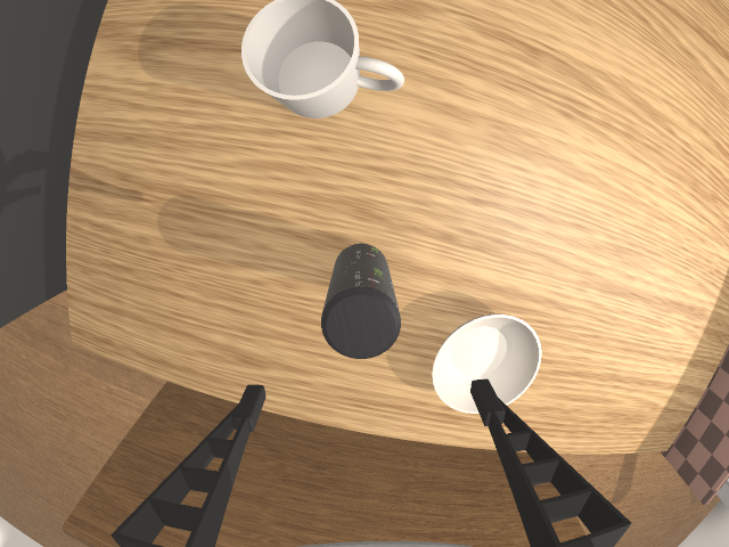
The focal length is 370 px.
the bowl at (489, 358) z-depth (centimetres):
39
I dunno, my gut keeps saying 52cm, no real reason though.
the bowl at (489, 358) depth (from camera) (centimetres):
39
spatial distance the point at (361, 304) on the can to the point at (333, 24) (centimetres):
22
